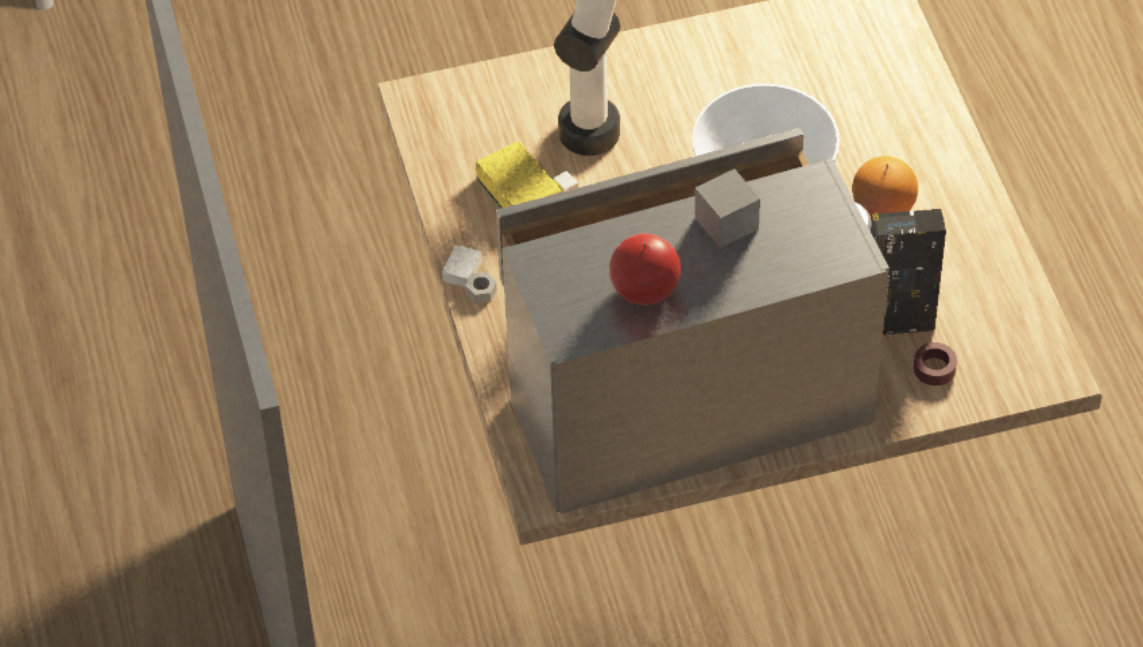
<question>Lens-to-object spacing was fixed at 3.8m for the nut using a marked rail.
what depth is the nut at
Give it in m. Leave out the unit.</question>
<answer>3.8</answer>
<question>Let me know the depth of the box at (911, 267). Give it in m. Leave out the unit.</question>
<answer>3.65</answer>
